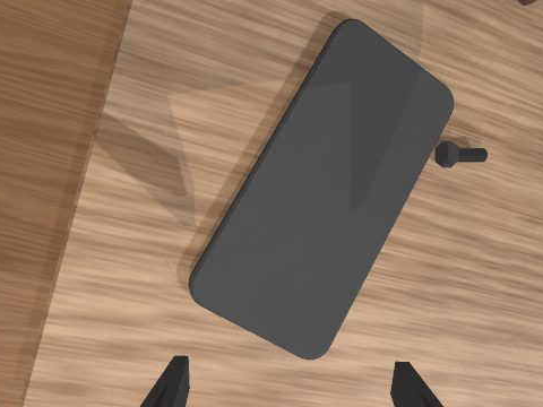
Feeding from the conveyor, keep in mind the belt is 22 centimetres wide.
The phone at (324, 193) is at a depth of 20.3 centimetres.
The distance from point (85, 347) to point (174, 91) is 12.1 centimetres.
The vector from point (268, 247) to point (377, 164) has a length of 6.9 centimetres.
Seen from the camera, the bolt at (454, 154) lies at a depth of 21.6 centimetres.
